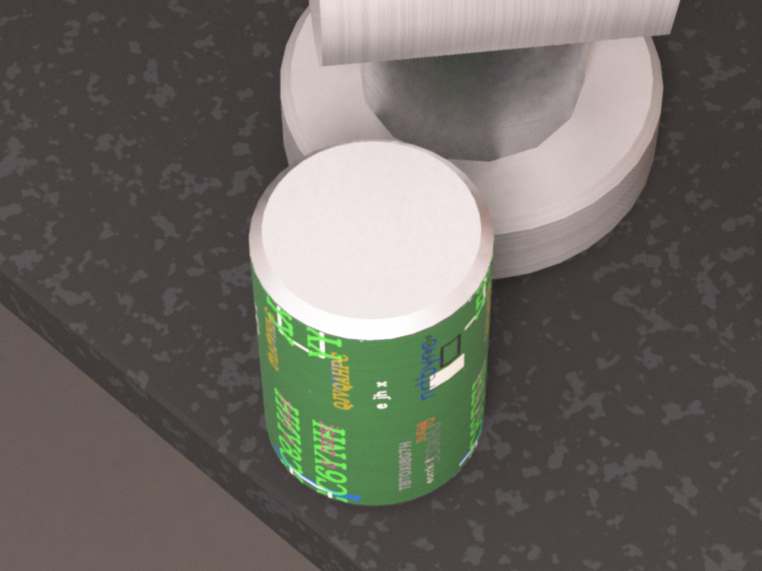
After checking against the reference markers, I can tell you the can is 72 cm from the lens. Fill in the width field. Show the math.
Distance from the camera = 72.0 cm (your figure)
Opposite edges: (256, 322), (489, 322)
Span in the image = 489 - 256 = 233 px
Focal length ≈ 2360 px
Physical span = distance from the camera · span in the image / focal length = 72.0 · 233 / 2360 = 7.1 cm
